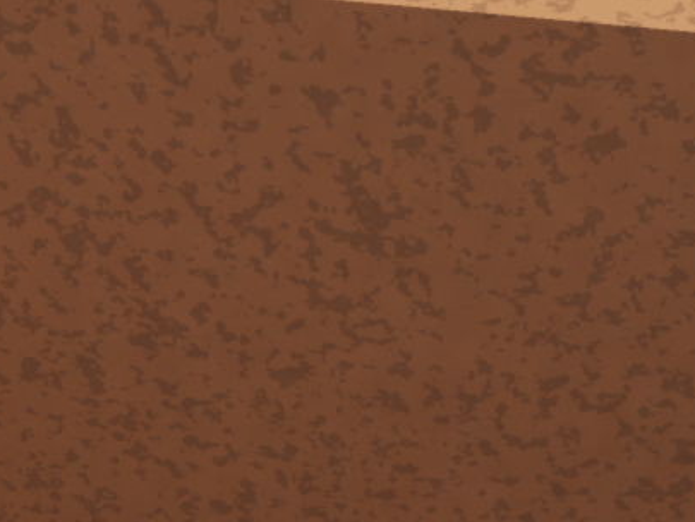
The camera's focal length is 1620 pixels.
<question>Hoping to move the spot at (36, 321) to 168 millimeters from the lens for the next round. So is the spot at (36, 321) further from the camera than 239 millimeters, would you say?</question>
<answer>no</answer>
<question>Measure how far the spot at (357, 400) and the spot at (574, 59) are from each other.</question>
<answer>51 millimeters</answer>
